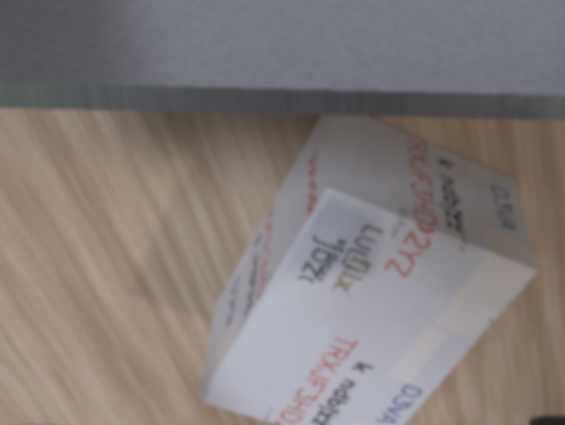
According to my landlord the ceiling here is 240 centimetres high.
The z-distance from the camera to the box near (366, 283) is 15 centimetres.
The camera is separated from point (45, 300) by 20 centimetres.
